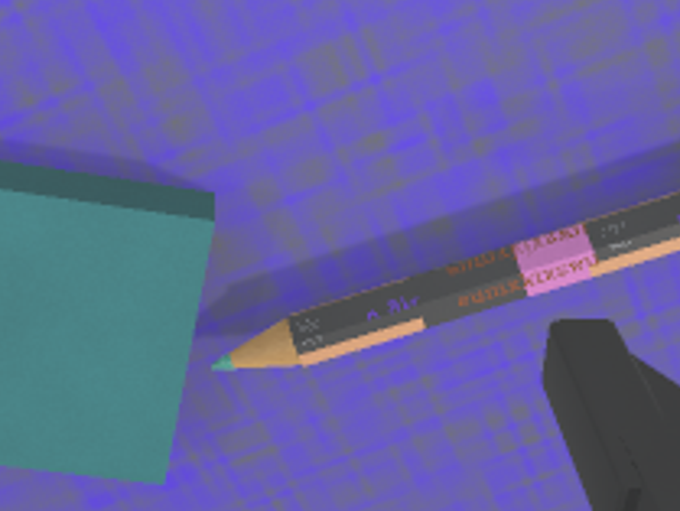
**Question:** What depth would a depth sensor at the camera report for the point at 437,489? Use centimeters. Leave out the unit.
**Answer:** 21.9

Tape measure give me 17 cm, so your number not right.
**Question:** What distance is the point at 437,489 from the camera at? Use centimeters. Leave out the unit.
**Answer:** 17

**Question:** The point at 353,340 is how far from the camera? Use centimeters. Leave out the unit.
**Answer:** 14.4

